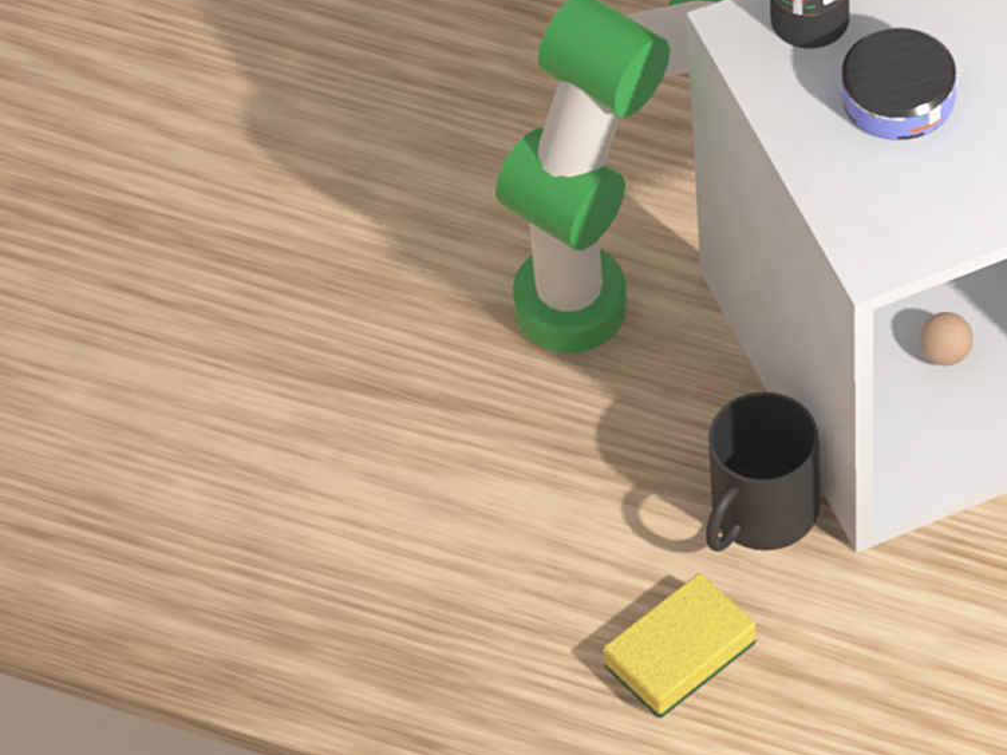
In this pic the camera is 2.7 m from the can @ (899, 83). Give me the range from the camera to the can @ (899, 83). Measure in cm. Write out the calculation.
Distance from the camera ≈ 270.0 cm, as given
Answer: 270.0 cm
